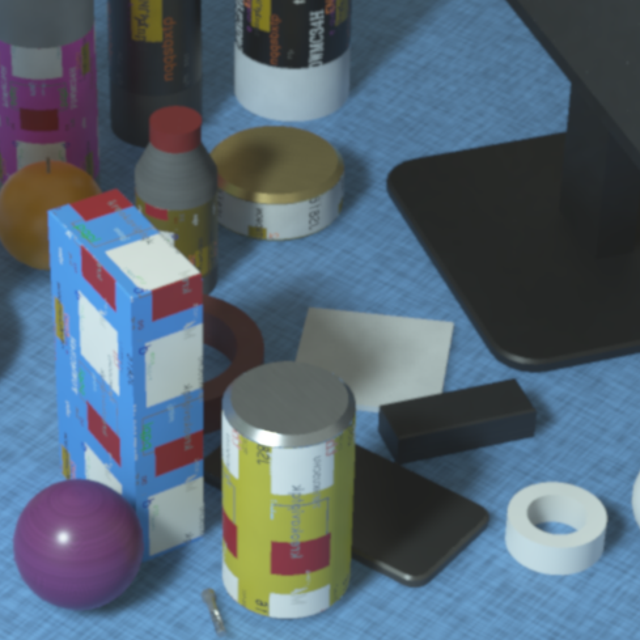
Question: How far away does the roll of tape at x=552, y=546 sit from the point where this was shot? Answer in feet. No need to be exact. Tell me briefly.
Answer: The camera sees the roll of tape at x=552, y=546 at a depth of 4 feet.

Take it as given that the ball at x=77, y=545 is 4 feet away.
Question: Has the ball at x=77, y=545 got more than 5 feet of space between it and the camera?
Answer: No.

